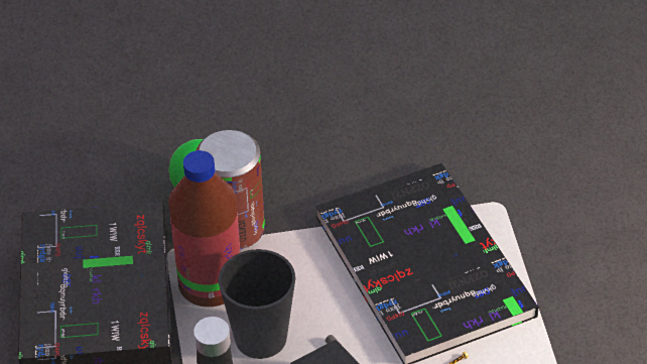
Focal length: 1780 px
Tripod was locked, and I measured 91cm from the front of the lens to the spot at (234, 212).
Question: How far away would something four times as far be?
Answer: 364cm

